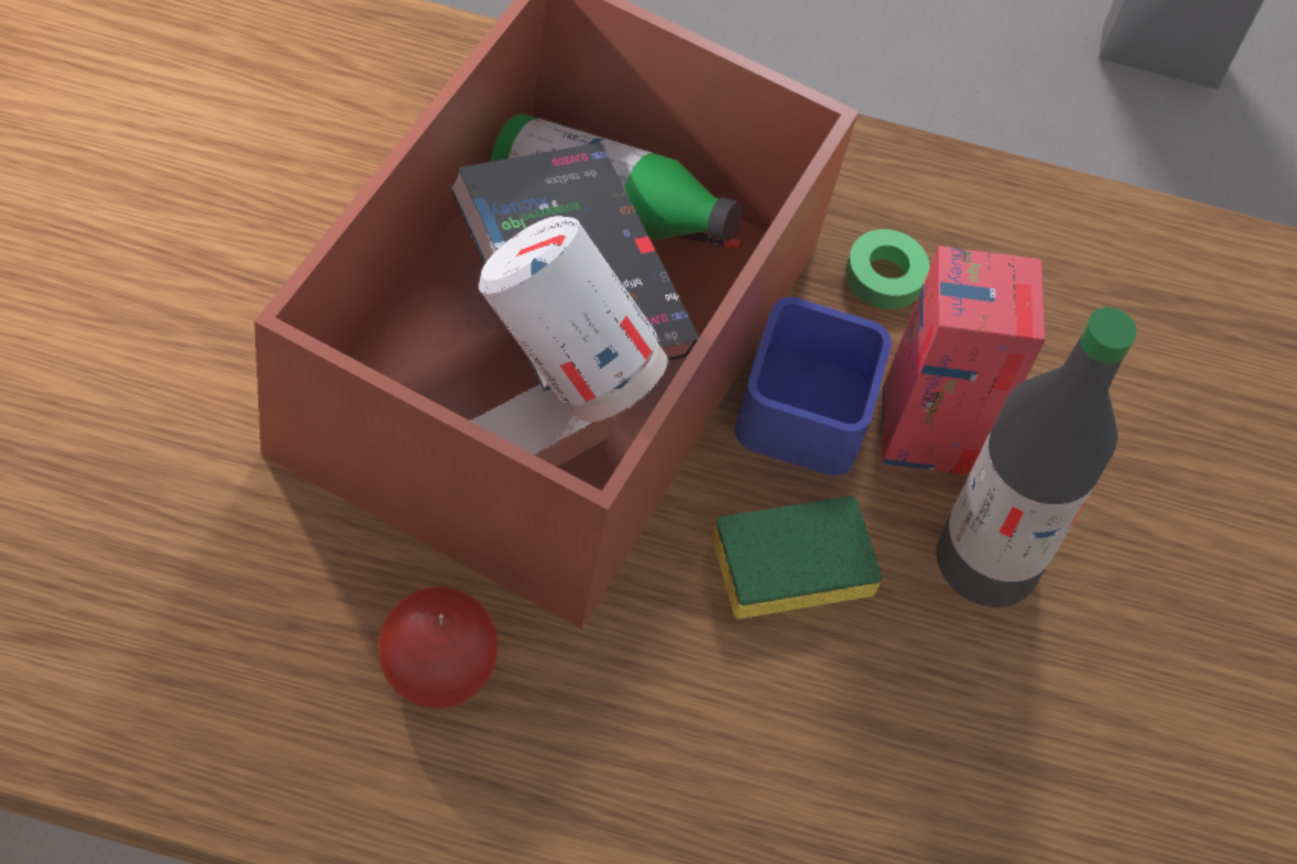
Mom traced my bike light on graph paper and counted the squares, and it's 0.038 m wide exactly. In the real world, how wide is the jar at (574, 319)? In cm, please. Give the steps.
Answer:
Depth ≈ 137.8 cm
Endpoints: (527, 353), (623, 286)
Span in the image = √((623 - 527)² + (353 - 286)²) = 117 px
Focal length ≈ 2130 px
Real span = depth · span in the image / focal length = 137.8 · 117 / 2130 = 7.6 cm
